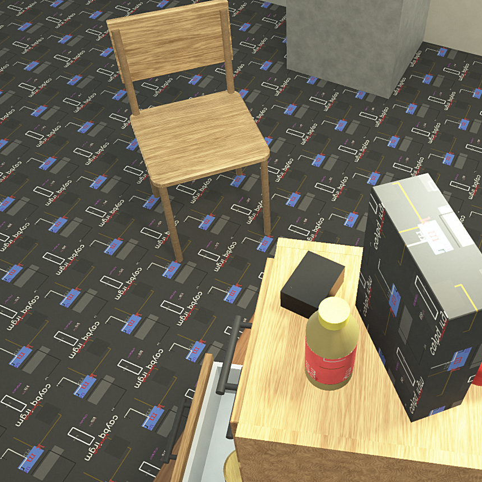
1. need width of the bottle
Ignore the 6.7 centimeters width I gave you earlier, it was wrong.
roughly 5.2 centimeters
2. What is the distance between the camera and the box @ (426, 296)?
roughly 52.1 centimeters
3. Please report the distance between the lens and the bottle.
roughly 60.1 centimeters
